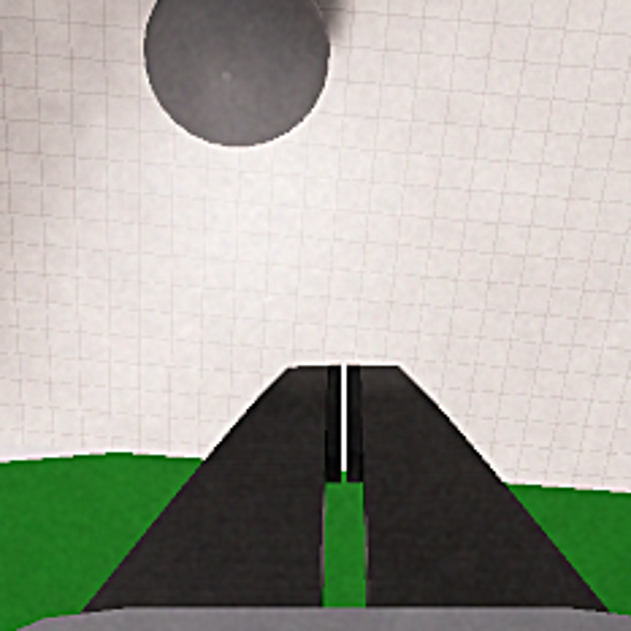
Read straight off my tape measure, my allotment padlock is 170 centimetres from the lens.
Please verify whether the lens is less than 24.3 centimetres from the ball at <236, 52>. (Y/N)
N
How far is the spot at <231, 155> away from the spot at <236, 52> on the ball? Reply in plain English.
Around 7.5 centimetres, point to point.
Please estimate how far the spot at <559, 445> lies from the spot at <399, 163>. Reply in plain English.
roughly 13.4 centimetres
